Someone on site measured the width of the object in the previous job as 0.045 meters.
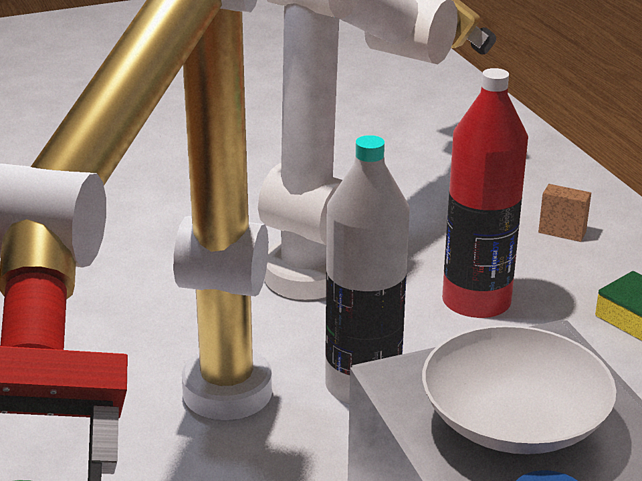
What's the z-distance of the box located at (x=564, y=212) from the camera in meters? 1.708
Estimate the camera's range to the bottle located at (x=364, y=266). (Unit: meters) 1.316
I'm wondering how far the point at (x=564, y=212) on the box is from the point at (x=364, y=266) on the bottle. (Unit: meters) 0.489
